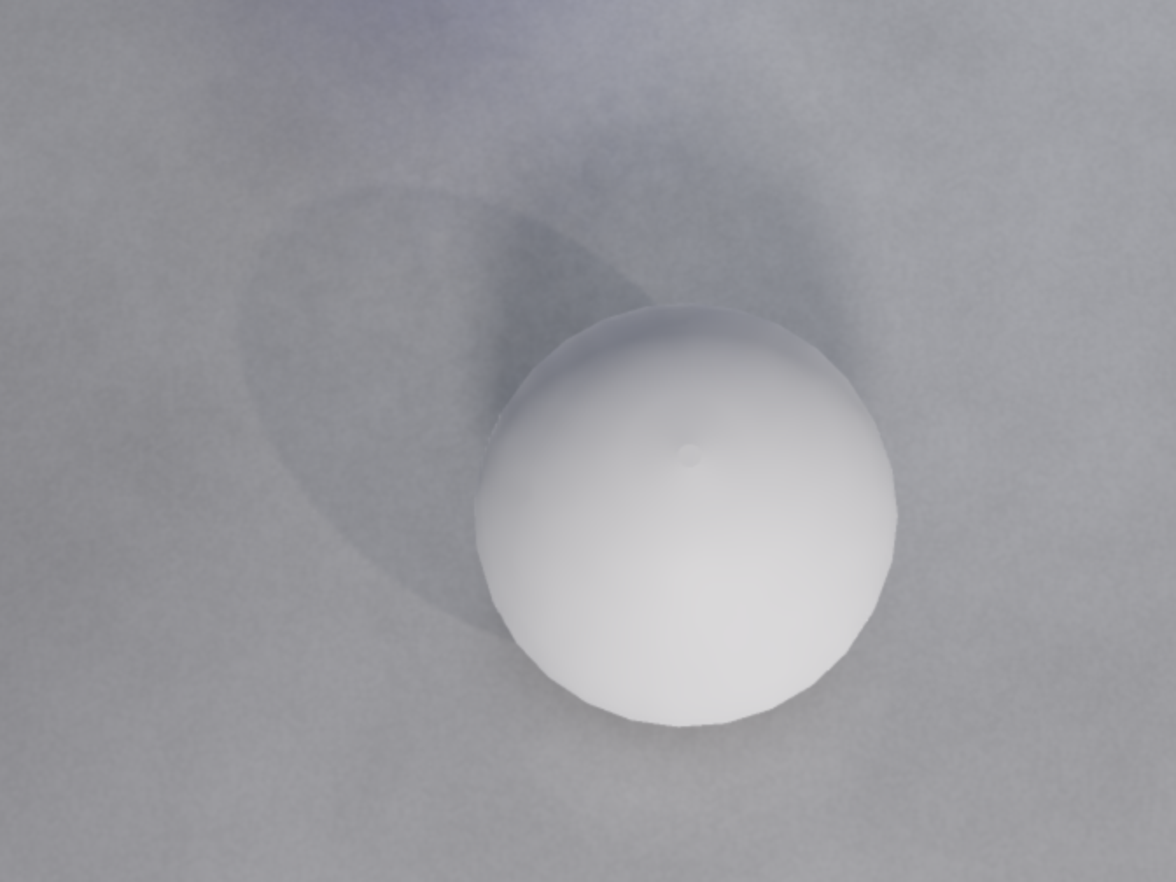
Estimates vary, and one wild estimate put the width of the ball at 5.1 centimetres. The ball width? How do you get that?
Distance from the camera ~ 21.0 cm
Edges: (536, 366), (834, 664)
Size in the image = sqrt((834 - 536)**2 + (664 - 366)**2) = 421 px
Focal length ~ 2150 px
Actual size = distance from the camera * size in the image / focal length = 21.0 * 421 / 2150 = 4.1 cm
